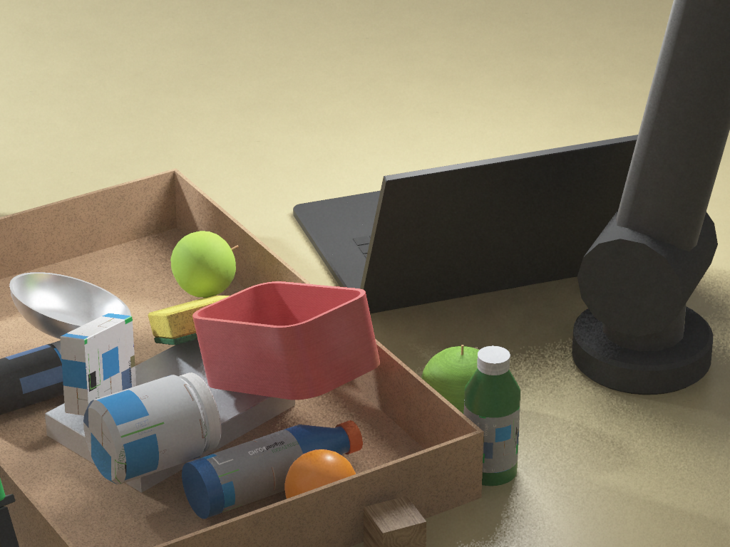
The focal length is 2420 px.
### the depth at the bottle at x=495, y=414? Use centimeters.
223 cm

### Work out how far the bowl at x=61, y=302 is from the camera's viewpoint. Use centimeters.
245 cm

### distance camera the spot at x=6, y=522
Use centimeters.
174 cm

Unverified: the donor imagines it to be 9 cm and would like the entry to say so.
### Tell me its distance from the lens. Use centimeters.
174 cm

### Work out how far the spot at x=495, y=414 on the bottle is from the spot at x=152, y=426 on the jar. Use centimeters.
32 cm

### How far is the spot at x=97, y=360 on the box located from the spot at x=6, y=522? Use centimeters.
55 cm

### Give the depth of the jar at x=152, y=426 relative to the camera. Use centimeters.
219 cm

